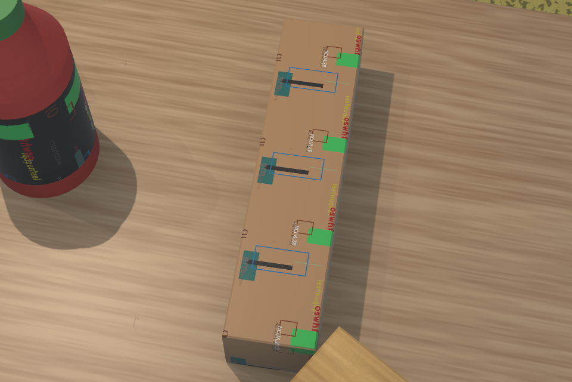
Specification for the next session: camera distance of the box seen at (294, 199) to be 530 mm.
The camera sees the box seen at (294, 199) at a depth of 523 mm.
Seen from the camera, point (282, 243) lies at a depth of 512 mm.
